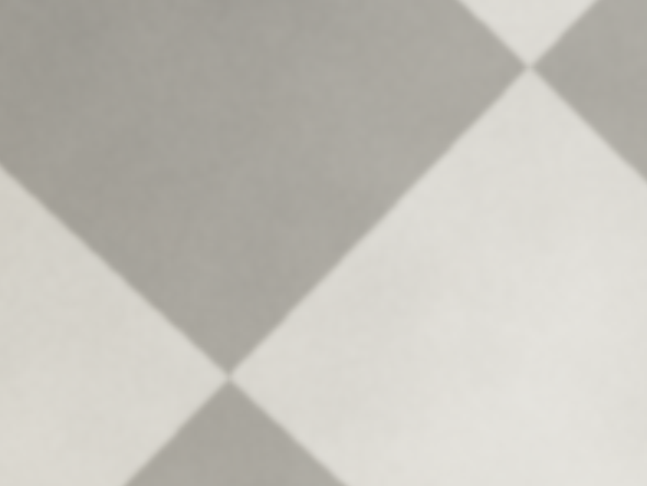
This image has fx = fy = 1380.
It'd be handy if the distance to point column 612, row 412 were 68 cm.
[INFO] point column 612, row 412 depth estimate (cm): 14.9
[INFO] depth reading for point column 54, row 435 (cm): 14.2
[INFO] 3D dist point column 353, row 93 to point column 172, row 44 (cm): 1.9
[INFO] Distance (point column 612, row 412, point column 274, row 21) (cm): 5.4
